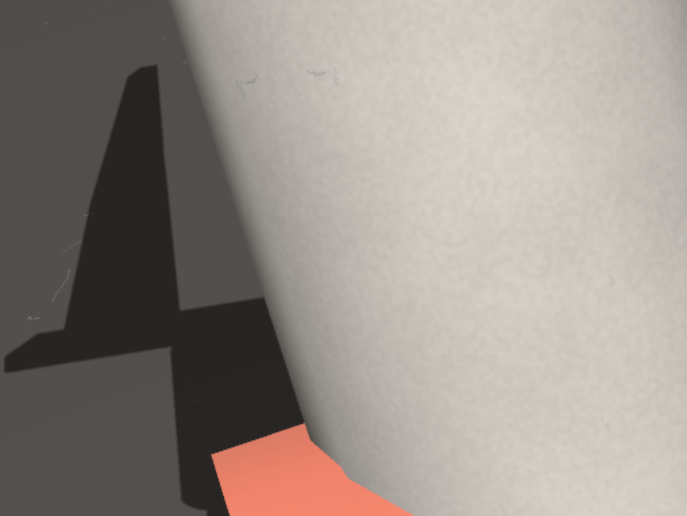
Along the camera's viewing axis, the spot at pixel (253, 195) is 10 inches out.
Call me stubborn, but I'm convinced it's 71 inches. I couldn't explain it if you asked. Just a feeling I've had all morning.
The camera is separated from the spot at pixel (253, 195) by 10 inches.
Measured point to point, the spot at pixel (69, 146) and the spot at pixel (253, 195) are 17 inches apart.
